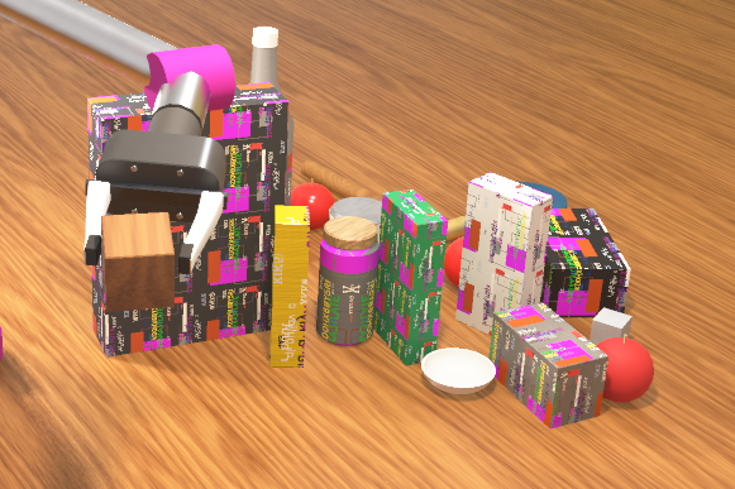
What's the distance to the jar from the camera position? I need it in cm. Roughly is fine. Close to 148 centimeters.
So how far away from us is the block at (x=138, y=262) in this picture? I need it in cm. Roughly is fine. Roughly 91 centimeters from the viewpoint.
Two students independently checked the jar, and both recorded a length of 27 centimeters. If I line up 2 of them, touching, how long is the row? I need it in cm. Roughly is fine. That would be 54 centimeters.
